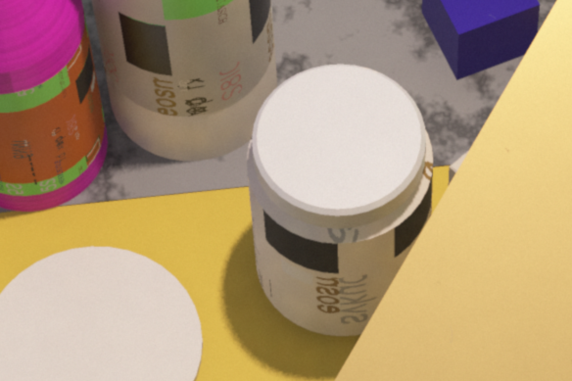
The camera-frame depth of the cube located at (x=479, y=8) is 1.17 m.
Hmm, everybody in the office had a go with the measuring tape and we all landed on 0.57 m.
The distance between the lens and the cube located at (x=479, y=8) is 0.57 m.
